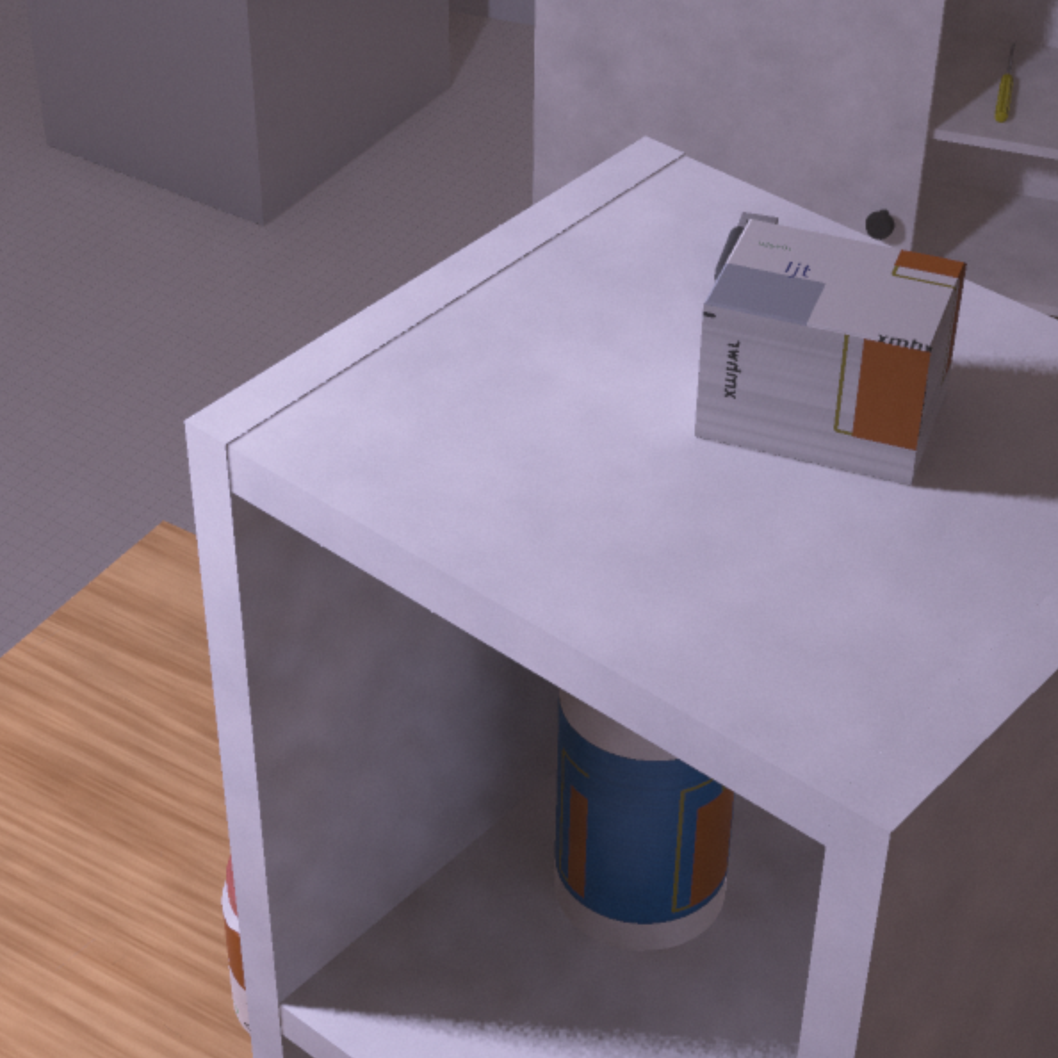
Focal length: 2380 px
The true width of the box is 0.07 m.
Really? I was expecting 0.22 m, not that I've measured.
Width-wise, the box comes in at 0.07 m.
